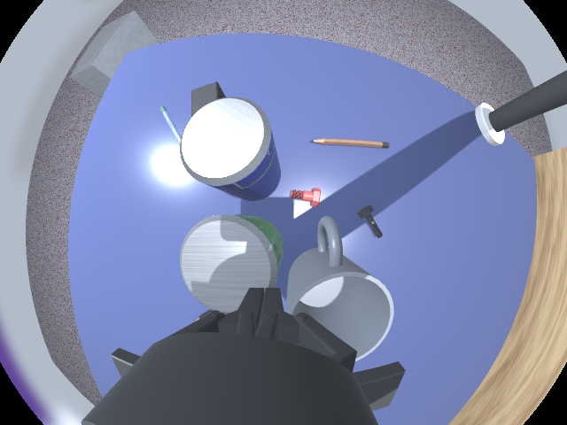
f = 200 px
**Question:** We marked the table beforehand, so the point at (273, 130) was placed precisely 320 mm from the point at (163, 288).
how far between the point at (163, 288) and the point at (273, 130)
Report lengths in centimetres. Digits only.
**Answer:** 32

